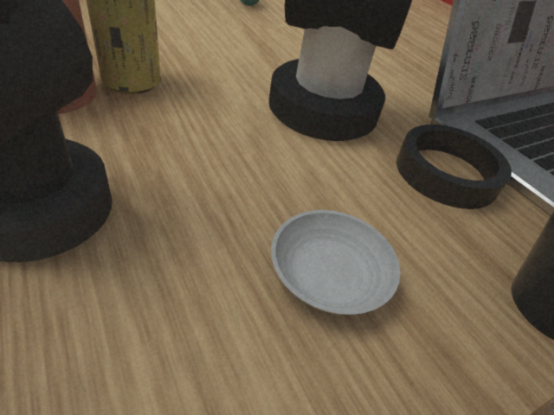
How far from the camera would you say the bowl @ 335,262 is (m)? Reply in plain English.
Depth: 0.273 meters.
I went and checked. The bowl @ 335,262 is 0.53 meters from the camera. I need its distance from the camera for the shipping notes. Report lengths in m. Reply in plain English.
From what you told me, 0.53 meters.
